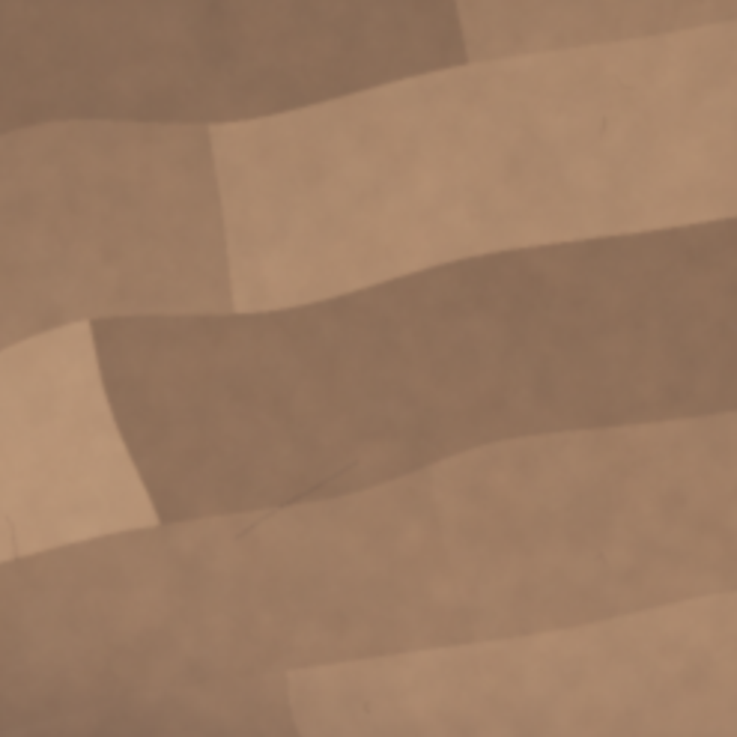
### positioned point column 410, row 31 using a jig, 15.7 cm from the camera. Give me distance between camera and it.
15.7 cm

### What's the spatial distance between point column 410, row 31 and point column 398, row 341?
roughly 3.6 cm

